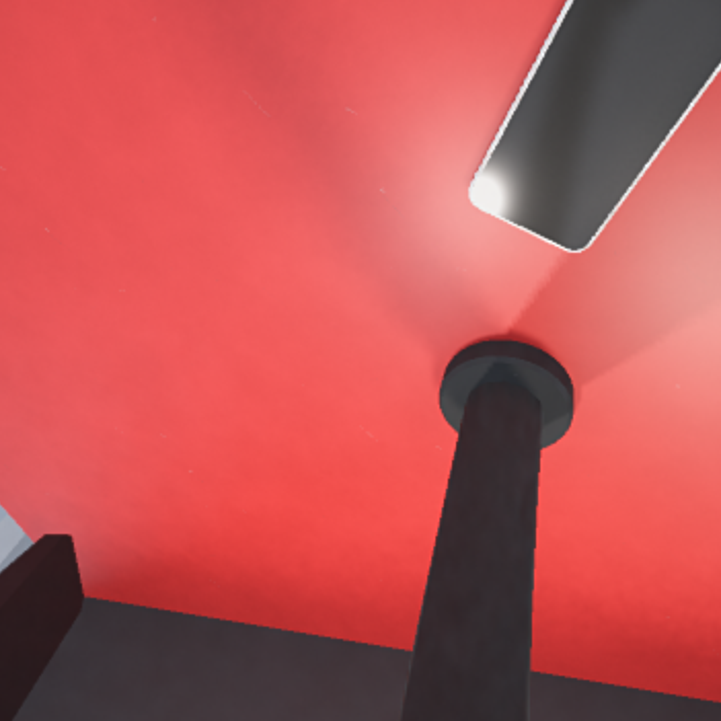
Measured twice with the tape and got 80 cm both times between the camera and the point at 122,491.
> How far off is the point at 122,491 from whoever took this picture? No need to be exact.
I'll go with the given 80 cm.
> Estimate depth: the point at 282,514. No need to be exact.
72 cm from the camera.
